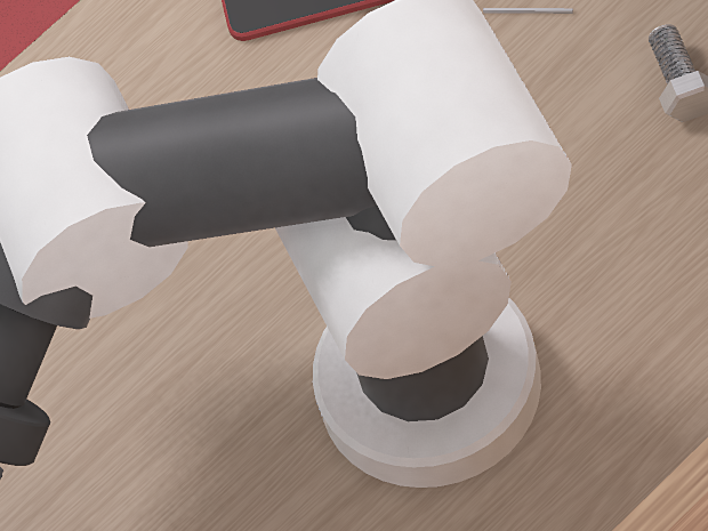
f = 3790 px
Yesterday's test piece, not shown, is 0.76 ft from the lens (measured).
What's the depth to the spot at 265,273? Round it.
around 8 ft

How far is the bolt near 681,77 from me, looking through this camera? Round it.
around 8 ft

